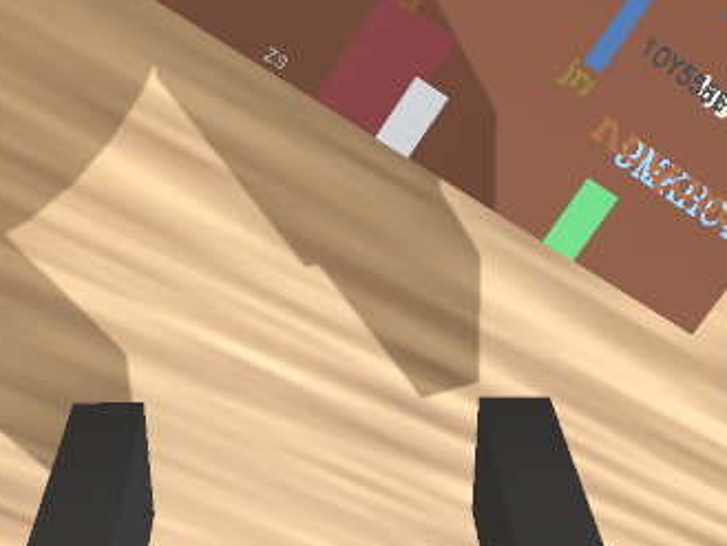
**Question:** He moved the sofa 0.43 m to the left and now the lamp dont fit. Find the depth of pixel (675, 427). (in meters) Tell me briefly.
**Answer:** I'd say 0.185 m.

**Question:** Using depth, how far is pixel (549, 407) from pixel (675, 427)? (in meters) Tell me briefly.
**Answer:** Roughly 0.045 m.

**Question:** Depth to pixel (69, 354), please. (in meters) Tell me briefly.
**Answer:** Depth: 0.15 m.

